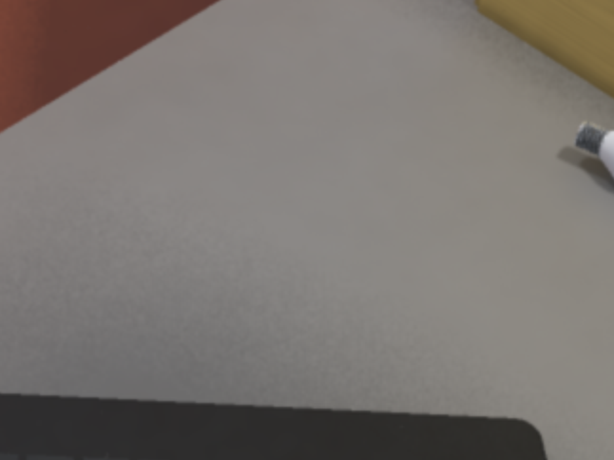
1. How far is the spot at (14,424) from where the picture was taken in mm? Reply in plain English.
The depth of the spot at (14,424) is 824 mm.
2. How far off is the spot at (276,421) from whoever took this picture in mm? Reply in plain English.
The depth of the spot at (276,421) is 846 mm.
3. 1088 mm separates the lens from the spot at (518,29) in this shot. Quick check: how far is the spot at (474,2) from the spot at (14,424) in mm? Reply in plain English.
The spot at (474,2) and the spot at (14,424) are 374 mm apart.
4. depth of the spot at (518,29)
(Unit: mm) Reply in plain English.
Along the camera's viewing axis, the spot at (518,29) is 1088 mm out.
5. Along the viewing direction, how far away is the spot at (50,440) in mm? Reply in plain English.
The depth of the spot at (50,440) is 821 mm.
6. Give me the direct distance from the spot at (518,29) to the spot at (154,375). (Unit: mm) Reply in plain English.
Taking depth into account, the spot at (518,29) and the spot at (154,375) are 298 mm apart.
